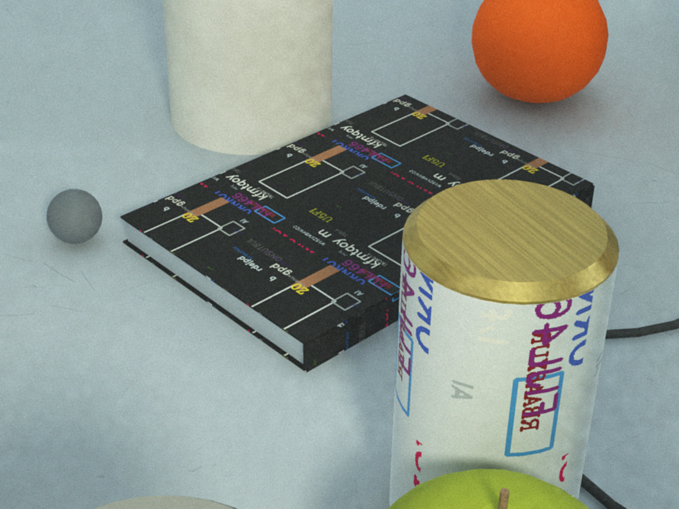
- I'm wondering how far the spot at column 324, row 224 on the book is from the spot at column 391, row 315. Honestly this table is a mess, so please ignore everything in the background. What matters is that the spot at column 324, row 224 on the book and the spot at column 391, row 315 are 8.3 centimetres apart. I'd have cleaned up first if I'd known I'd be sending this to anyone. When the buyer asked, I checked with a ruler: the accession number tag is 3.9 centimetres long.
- 8.3 centimetres
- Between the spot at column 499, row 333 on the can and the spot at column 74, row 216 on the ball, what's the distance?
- 35 centimetres
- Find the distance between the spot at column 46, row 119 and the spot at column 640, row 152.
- 41.8 centimetres
